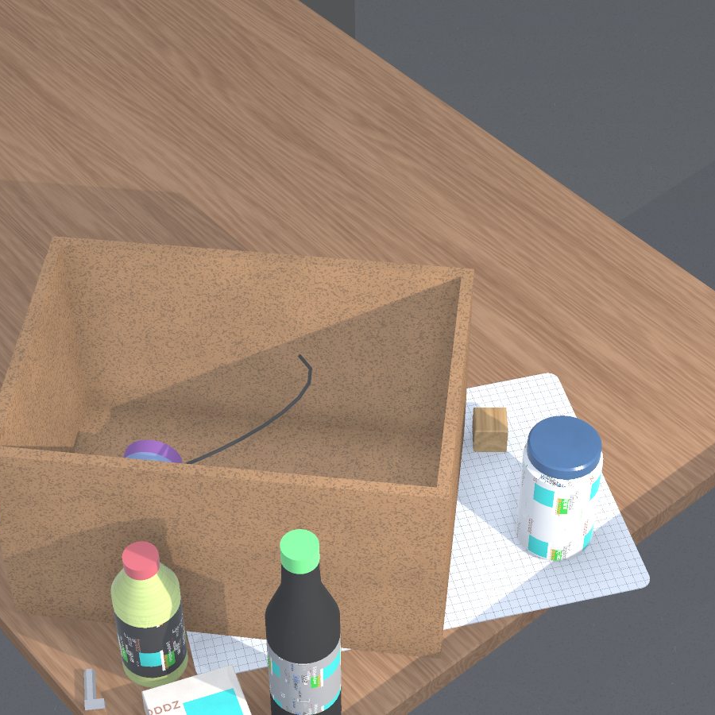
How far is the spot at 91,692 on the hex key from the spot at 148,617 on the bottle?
About 0.11 meters apart.
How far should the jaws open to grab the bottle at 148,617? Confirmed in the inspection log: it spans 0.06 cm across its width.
It looks closer to 0.06 meters, so I'd double-check that 0.06 cm.
